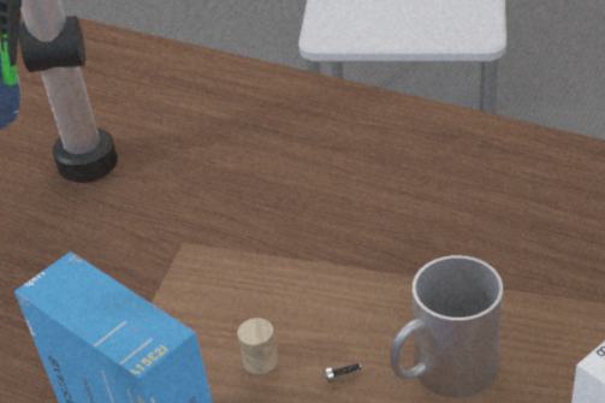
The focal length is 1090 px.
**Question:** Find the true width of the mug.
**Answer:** 3.5 inches.

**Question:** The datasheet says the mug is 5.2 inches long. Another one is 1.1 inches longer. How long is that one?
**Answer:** 6.3 inches.

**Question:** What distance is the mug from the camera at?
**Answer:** 38.7 inches.

